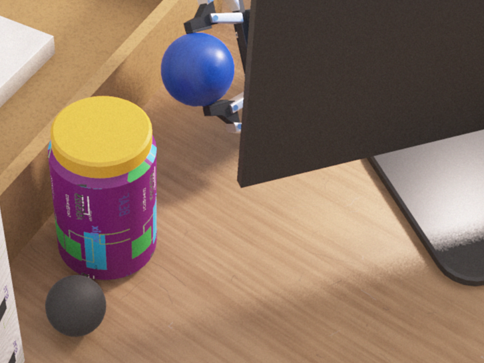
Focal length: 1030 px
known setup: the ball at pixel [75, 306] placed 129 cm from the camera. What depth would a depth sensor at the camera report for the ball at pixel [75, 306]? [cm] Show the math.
Depth ~ 129.0 cm (given)
So the depth is 129.0 cm.
